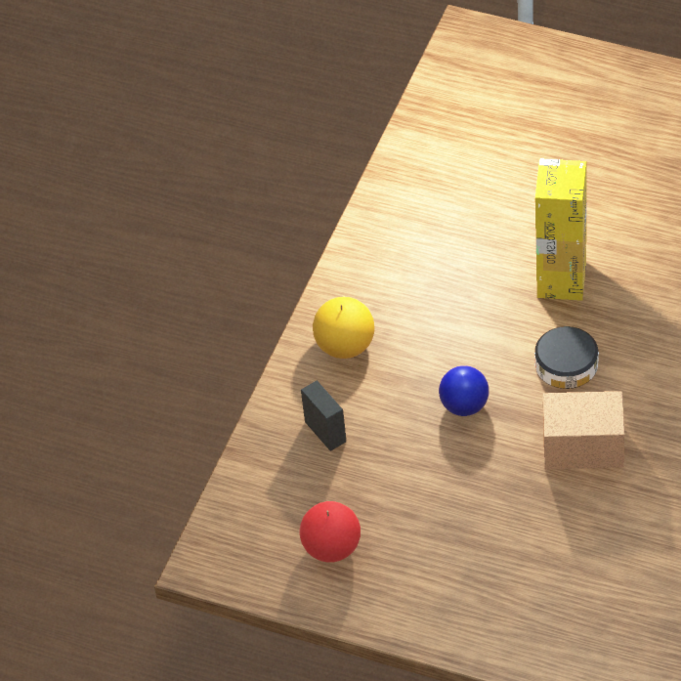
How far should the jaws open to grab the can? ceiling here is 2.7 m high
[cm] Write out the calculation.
Distance from the camera ≈ 379.2 cm
Endpoints: (534, 357), (597, 357)
Size in pixels = 597 - 534 = 63 px
Focal length ≈ 2850 px
Physical size = distance from the camera * size in pixels / focal length = 379.2 * 63 / 2850 = 8.4 cm
